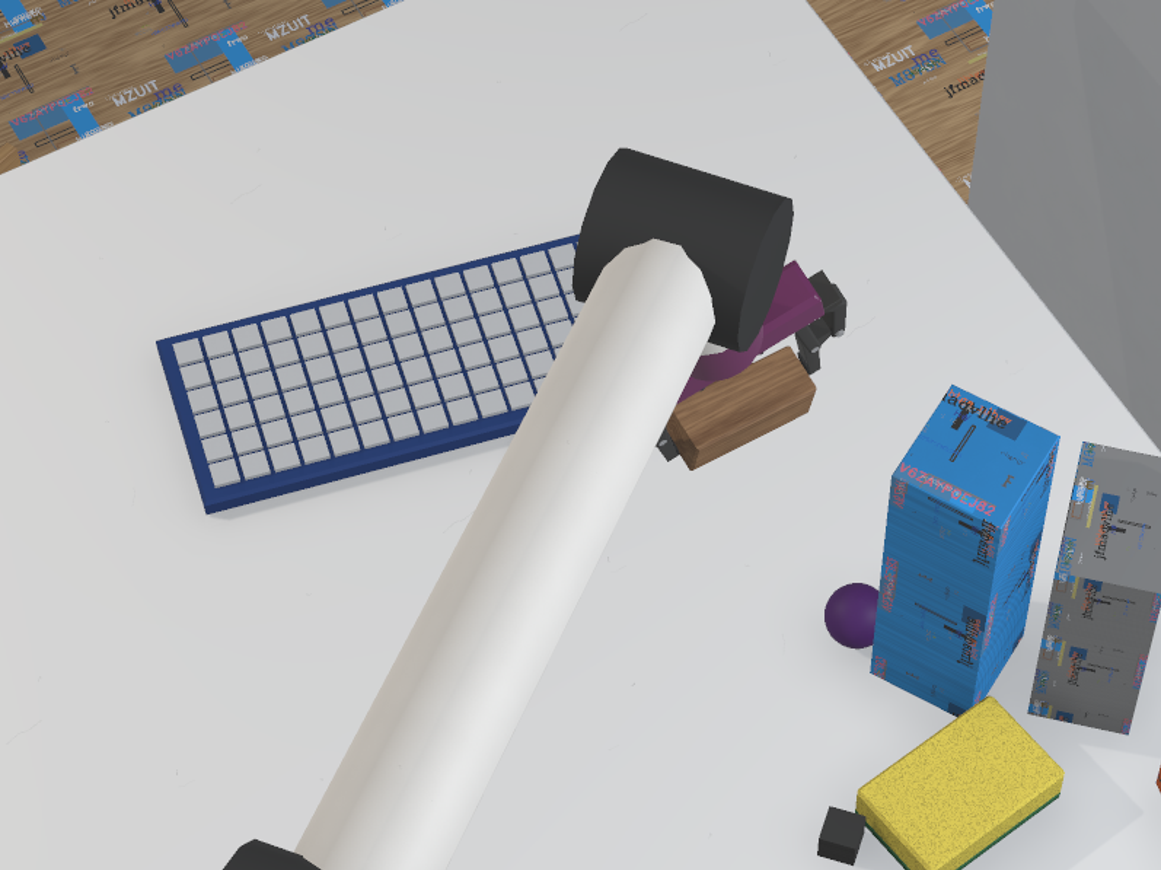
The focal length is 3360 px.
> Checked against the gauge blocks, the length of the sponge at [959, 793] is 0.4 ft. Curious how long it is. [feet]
0.4 ft
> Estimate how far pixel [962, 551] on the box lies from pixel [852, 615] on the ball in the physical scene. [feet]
about 0.6 ft
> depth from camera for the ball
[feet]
about 7.3 ft
